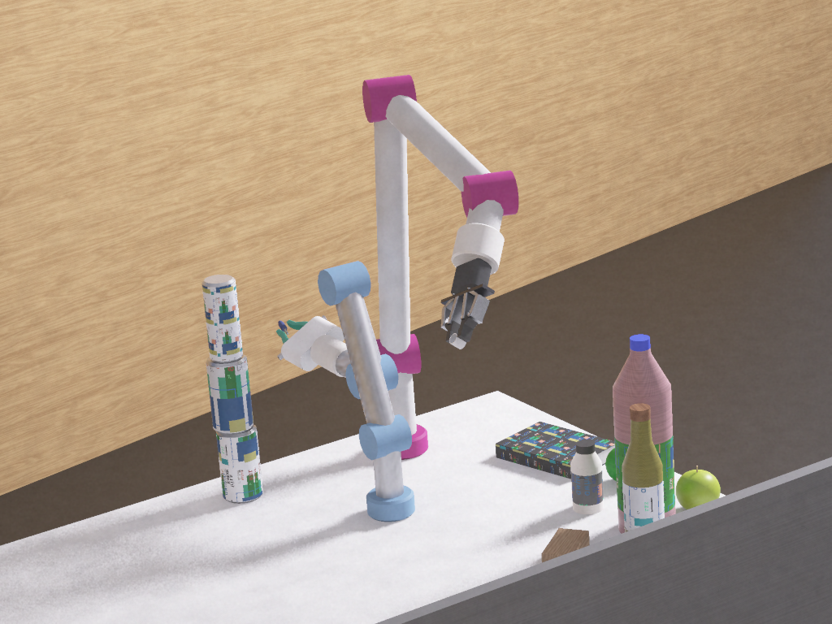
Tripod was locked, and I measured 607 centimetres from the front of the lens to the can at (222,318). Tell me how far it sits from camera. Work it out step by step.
Depth ≈ 607.0 cm (your figure)
So the depth is 607.0 cm.
